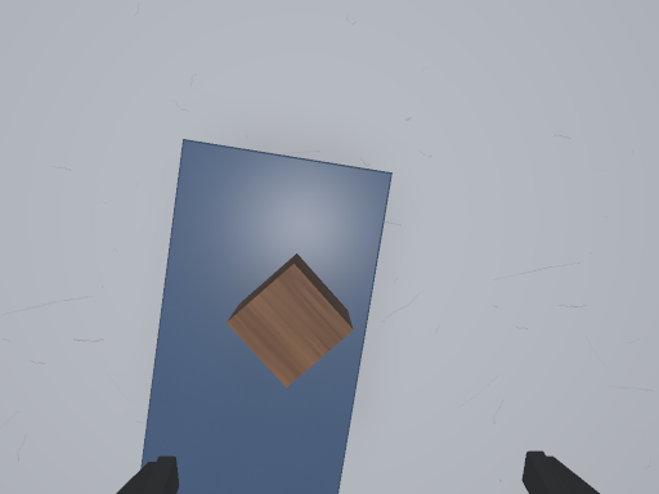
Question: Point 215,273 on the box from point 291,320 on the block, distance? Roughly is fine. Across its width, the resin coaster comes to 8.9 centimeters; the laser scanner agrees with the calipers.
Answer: 5 centimeters

